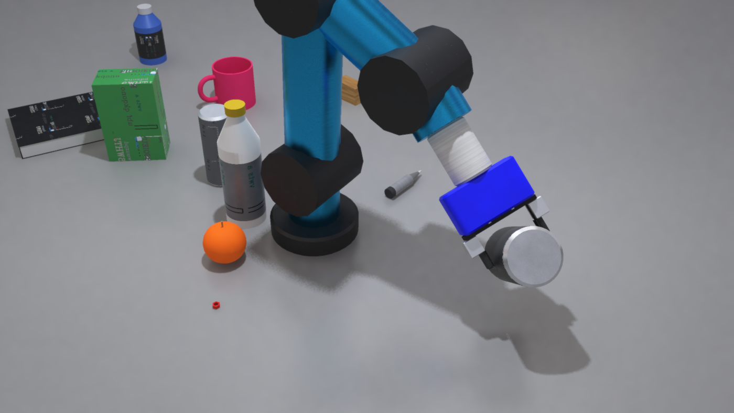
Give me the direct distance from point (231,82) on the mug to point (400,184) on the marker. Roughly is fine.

42 centimeters

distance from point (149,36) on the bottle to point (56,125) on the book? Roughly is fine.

33 centimeters

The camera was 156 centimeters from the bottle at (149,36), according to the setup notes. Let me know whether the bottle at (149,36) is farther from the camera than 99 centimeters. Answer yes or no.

Yes

